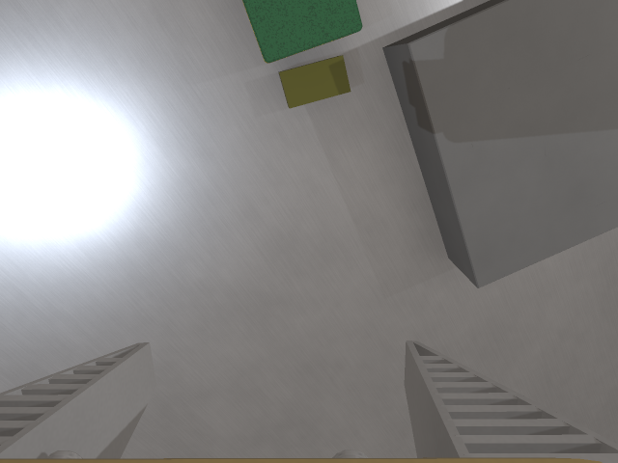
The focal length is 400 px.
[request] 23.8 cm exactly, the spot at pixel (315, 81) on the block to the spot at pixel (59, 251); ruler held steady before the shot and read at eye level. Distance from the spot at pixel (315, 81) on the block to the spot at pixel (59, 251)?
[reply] 23.8 cm
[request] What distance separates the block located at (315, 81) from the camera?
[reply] It's 27.7 cm away.
